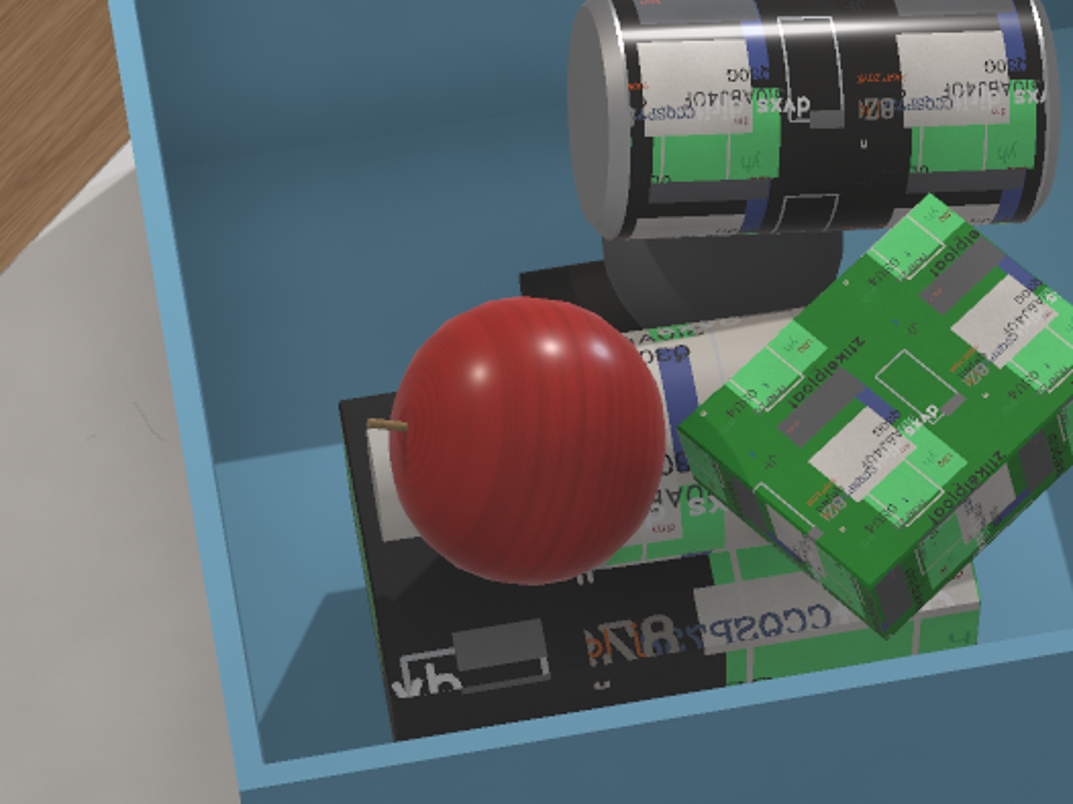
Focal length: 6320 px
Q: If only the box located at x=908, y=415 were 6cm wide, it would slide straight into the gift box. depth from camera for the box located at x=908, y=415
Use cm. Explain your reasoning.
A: True size: about 9.8 cm
Edge pixels: (771, 544), (1045, 284)
Size in pixels = sqrt((1045 - 771)^2 + (544 - 284)^2) = 378 px
Depth = focal length * true size / size in pixels = 6320 * 9.8 / 378 = 163.9 cm
